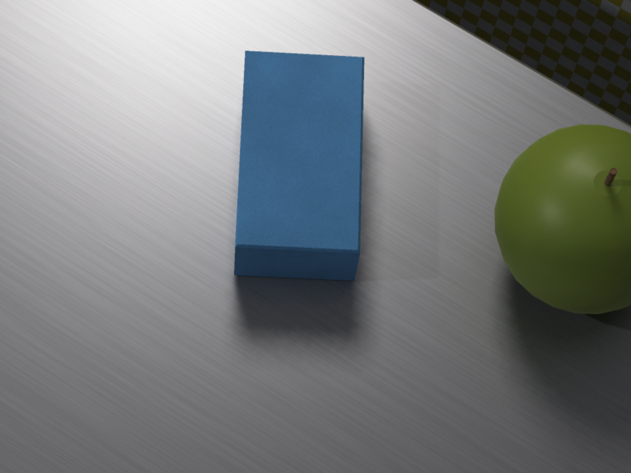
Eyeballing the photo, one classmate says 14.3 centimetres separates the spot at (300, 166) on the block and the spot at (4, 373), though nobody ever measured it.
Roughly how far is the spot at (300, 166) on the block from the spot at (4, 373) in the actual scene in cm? roughly 13.1 centimeters
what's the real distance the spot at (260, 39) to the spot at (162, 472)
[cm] roughly 18 centimeters
